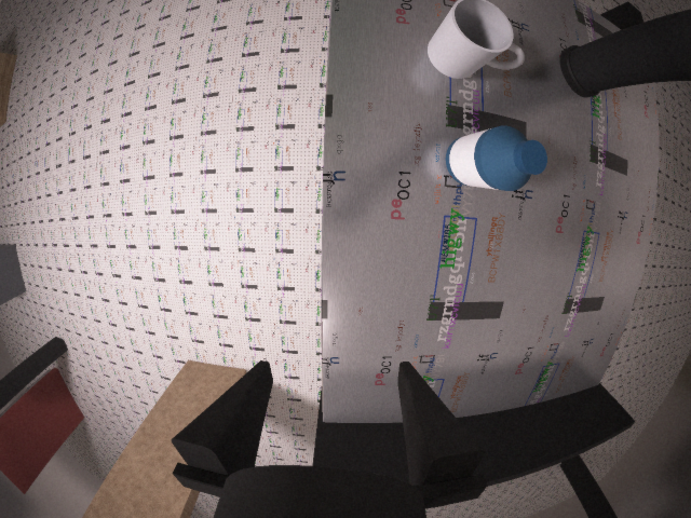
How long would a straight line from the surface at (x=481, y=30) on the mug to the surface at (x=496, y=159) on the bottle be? 19.2 cm.
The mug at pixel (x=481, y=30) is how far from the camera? 23.2 cm.
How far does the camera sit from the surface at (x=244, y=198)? 102.7 cm.
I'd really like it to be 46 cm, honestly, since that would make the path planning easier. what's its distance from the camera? 102.7 cm.
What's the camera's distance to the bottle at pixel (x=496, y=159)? 21.7 cm.
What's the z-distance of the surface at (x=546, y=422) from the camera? 40 cm.
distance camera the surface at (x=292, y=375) 127.2 cm.
